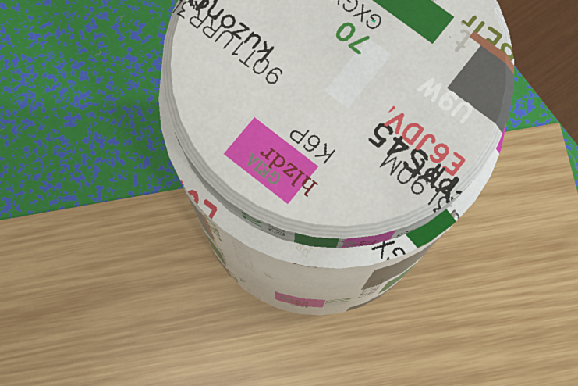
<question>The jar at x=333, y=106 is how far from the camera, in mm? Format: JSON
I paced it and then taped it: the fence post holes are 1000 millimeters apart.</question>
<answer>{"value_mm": 173}</answer>
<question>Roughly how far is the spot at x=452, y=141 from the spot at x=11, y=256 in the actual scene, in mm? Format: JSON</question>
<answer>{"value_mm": 176}</answer>
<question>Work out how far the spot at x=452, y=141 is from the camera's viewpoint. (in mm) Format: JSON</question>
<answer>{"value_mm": 171}</answer>
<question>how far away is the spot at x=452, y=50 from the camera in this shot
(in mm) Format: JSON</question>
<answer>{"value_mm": 175}</answer>
